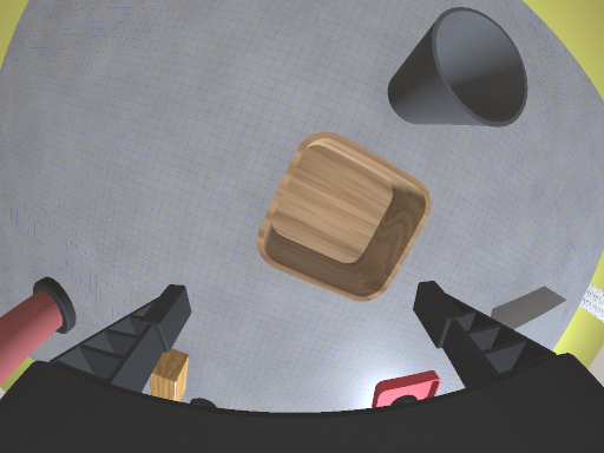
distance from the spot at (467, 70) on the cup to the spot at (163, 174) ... 29.2 cm
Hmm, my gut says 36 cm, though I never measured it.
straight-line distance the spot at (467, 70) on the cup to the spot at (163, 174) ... 29.2 cm
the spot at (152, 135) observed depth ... 21.9 cm
